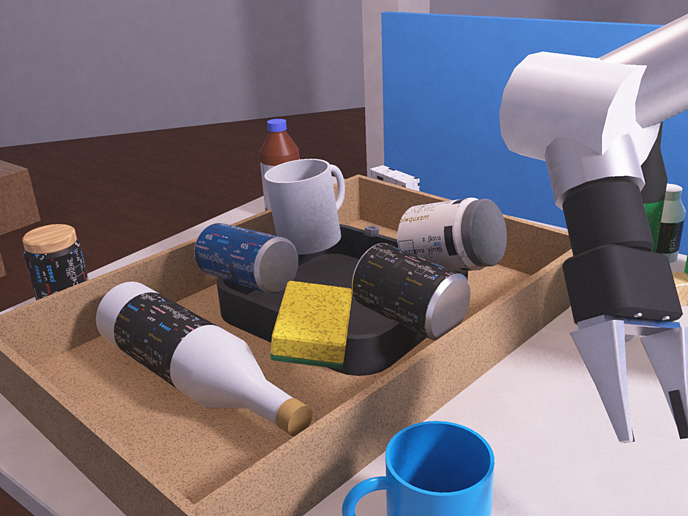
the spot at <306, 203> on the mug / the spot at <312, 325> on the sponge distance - 23.2 cm
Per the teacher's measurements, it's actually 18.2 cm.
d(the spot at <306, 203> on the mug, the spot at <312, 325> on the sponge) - 18.2 cm
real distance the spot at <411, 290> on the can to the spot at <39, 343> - 33.4 cm
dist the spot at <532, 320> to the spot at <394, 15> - 65.4 cm
